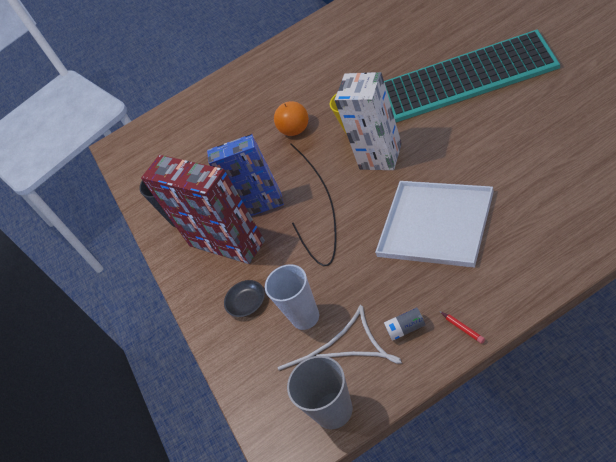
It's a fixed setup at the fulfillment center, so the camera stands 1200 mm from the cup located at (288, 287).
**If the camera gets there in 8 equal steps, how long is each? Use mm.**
150 mm.

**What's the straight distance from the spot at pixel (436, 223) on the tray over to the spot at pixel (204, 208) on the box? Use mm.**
408 mm.

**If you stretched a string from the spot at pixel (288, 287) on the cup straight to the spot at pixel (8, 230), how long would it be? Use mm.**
1902 mm.

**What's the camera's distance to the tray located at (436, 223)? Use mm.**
1261 mm.

